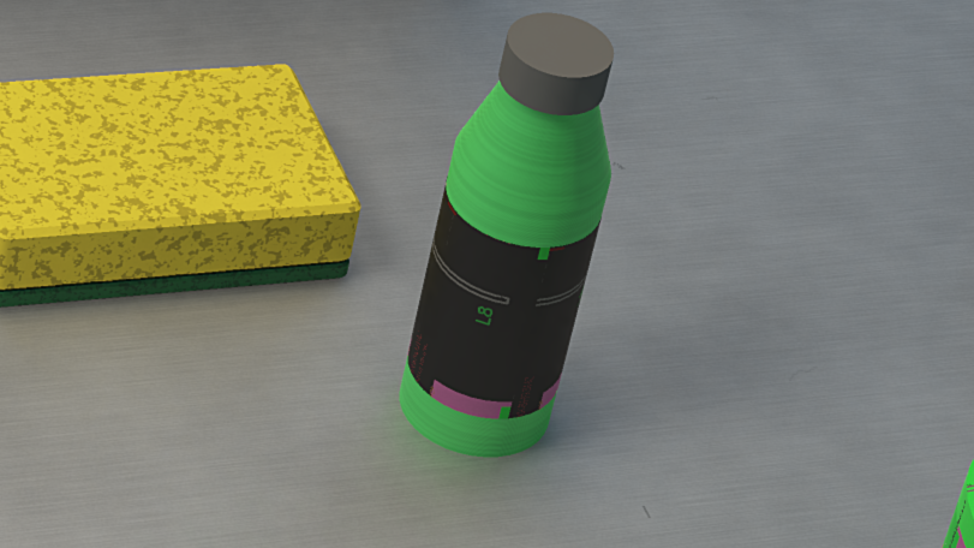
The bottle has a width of 4 cm.
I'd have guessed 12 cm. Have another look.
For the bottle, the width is 4 cm.
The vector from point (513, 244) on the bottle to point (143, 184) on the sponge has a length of 13 cm.
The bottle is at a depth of 108 cm.
